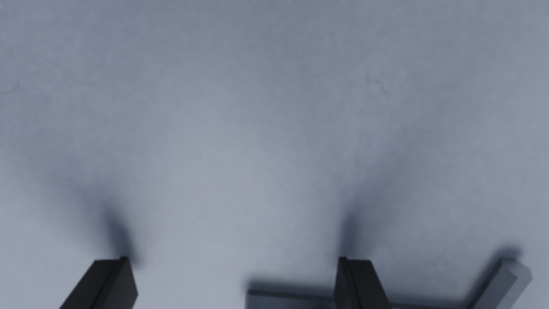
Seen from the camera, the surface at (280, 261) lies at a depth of 10 centimeters.
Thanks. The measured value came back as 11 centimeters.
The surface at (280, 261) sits 11 centimeters from the camera.
